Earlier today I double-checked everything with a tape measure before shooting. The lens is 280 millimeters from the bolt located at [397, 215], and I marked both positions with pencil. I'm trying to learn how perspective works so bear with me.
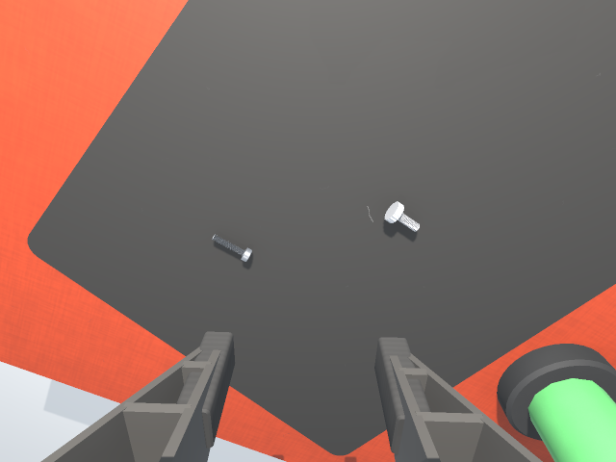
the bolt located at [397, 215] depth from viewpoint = 280 millimeters.
